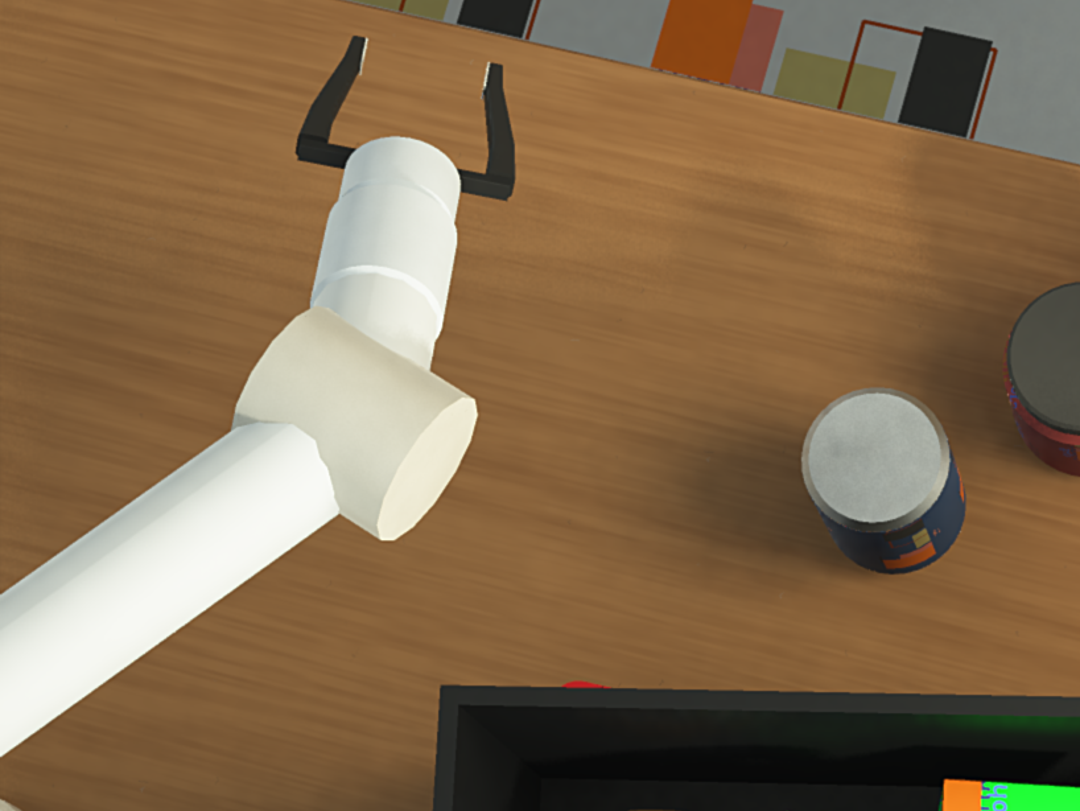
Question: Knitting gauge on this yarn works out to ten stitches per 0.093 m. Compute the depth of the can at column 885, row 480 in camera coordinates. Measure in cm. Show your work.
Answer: Physical size ~ 7.1 cm
Edges: (820, 513), (949, 448)
Size in pixels = sqrt((949 - 820)**2 + (513 - 448)**2) = 144 px
Focal length ~ 4090 px
Depth = focal length * physical size / size in pixels = 4090 * 7.1 / 144 = 201.7 cm
